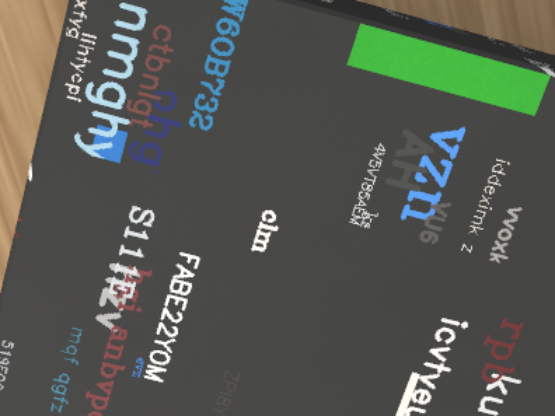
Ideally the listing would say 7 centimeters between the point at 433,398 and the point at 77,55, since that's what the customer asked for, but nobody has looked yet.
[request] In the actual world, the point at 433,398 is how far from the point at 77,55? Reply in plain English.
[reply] Around 8.8 centimeters.
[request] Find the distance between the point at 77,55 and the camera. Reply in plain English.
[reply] 15.3 centimeters from the camera.
